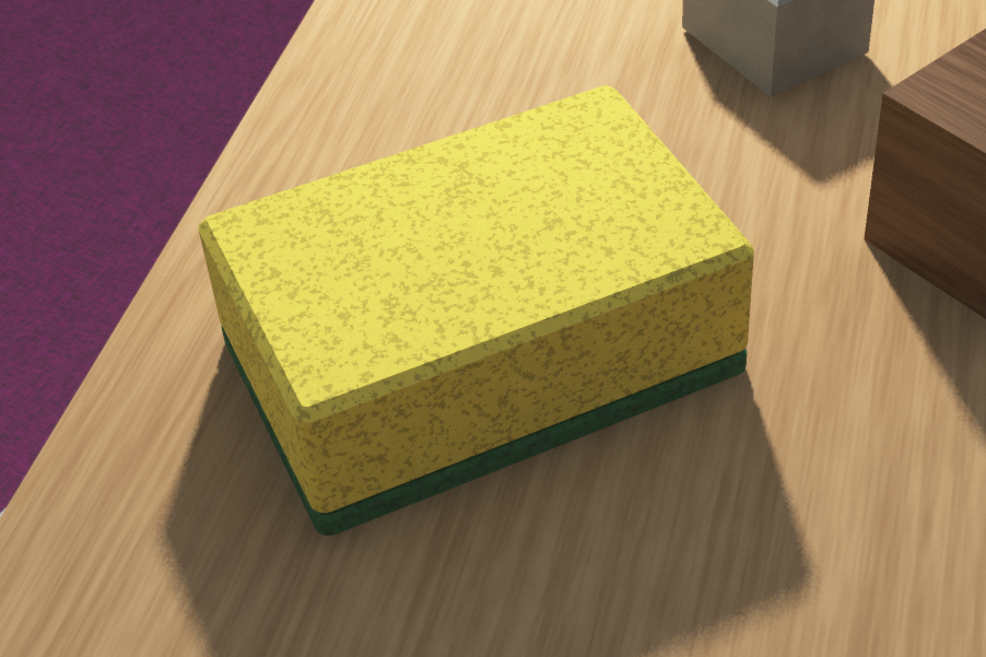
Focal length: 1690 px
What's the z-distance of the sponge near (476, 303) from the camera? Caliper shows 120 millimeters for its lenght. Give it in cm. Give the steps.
Actual size ~ 12.0 cm (given)
Endpoints: (245, 385), (712, 201)
Apparent size = sqrt((712 - 245)**2 + (385 - 201)**2) = 502 px
Distance = focal length * actual size / apparent size = 1690 * 12.0 / 502 = 40.4 cm
